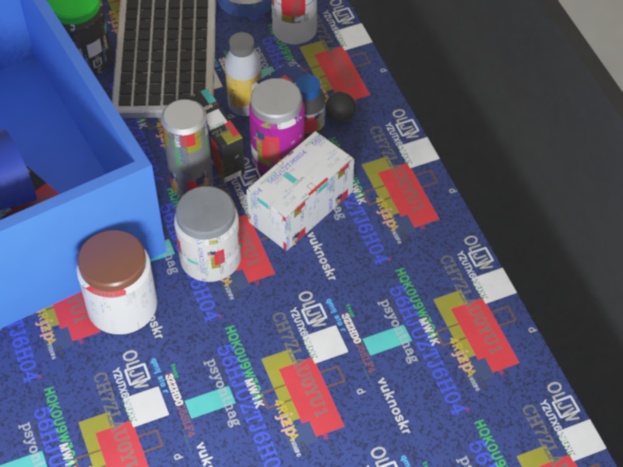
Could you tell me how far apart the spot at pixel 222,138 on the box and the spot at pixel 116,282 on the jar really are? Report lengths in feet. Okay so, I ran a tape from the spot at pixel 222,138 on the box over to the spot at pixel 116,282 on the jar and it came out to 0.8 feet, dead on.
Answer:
I'll go with the given 0.8 feet.
